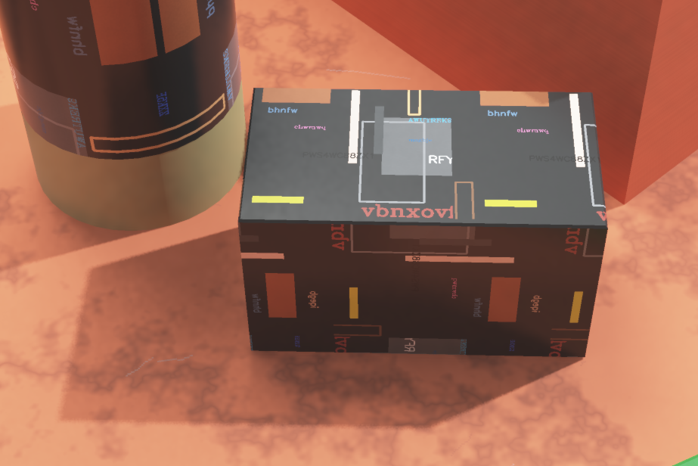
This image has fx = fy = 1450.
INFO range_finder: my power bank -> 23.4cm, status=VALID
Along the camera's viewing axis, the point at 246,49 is 64.7cm out.
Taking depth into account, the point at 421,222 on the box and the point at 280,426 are 9.2cm apart.
